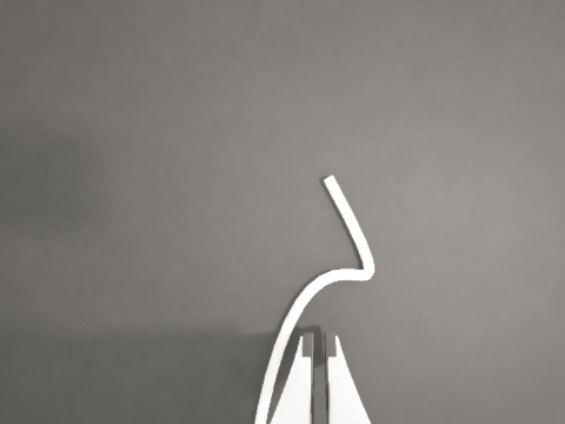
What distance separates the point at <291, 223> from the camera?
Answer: roughly 147 millimetres
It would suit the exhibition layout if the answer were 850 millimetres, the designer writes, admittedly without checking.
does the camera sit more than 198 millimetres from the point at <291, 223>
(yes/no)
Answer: no
